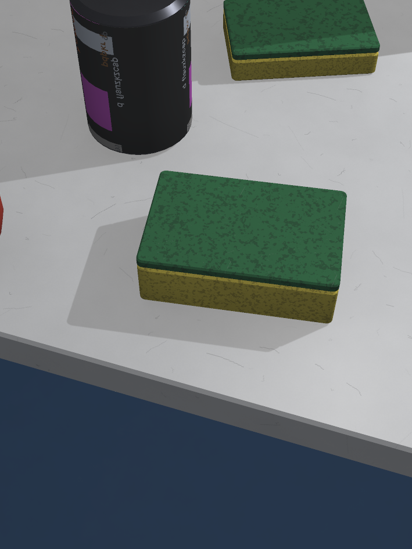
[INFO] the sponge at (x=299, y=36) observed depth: 60 centimetres
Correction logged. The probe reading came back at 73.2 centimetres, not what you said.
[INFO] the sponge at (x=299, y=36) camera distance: 73.2 centimetres
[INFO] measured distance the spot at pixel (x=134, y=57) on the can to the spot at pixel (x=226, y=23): 19.4 centimetres
